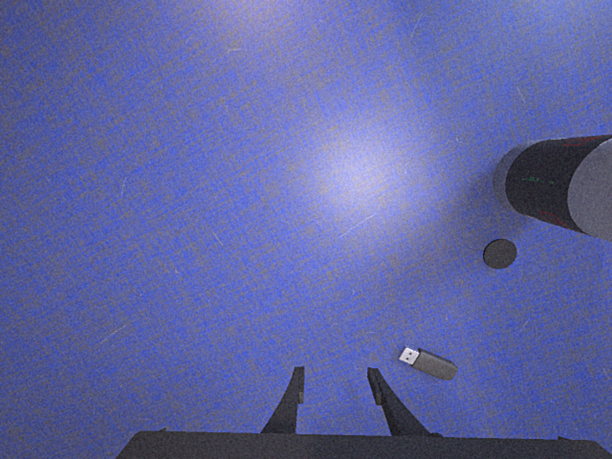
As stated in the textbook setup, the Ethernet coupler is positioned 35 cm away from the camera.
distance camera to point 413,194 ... 20.9 cm
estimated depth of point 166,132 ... 21 cm
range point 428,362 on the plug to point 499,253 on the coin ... 10.1 cm
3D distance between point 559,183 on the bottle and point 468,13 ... 11.9 cm
